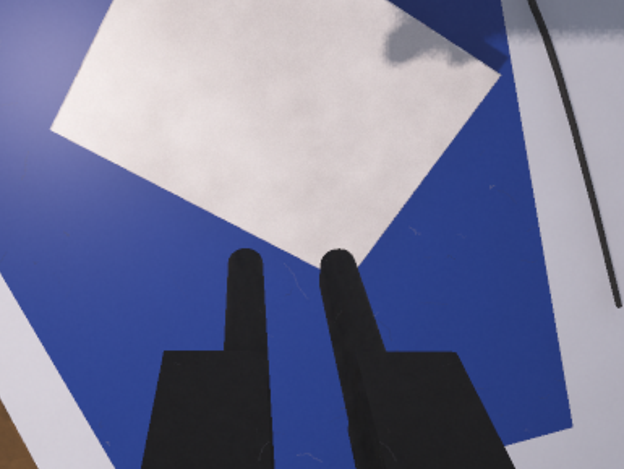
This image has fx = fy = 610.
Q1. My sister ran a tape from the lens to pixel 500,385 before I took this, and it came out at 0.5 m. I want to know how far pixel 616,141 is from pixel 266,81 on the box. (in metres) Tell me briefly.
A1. 0.238 m

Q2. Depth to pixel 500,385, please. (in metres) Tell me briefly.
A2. 0.5 m.

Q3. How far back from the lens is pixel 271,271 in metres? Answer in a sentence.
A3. The camera is 0.427 m from pixel 271,271.

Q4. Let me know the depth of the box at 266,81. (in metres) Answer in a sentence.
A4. It's 0.339 m away.

